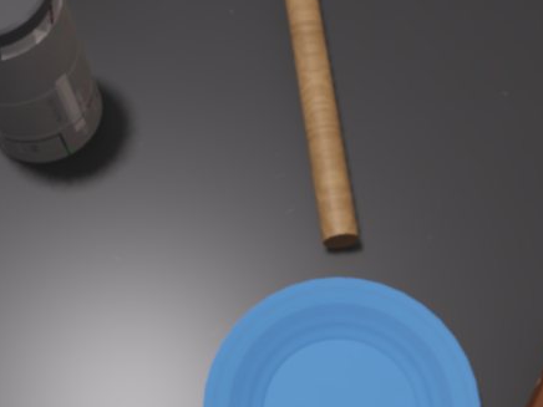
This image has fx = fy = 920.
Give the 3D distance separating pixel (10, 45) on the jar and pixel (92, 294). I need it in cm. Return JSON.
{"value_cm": 17.4}
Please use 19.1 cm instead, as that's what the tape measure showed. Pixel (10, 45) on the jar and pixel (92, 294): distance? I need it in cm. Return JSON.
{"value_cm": 19.1}
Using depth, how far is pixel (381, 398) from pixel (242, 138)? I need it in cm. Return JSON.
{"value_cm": 23.3}
